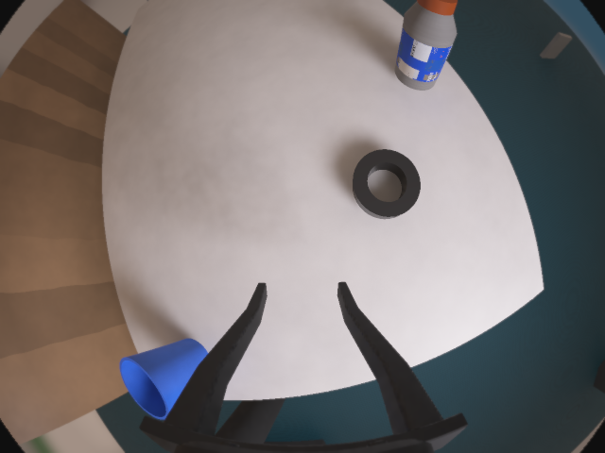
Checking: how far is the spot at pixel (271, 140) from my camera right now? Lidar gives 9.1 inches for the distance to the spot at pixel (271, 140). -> 9.1 inches.
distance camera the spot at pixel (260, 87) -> 9.5 inches.
